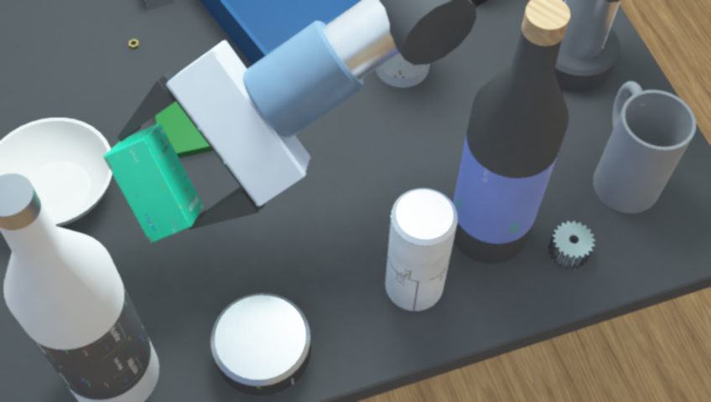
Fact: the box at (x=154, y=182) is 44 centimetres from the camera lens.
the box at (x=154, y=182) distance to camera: 44 centimetres
